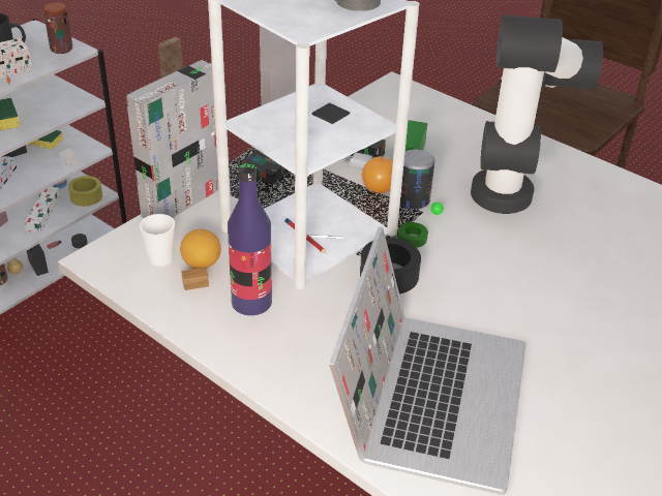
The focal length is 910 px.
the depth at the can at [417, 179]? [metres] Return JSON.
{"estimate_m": 1.89}

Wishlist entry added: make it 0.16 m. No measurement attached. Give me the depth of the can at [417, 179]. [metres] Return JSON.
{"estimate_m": 1.89}

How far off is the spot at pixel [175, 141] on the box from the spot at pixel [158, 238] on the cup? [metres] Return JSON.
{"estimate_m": 0.21}

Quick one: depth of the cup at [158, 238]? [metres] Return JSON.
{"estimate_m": 1.72}

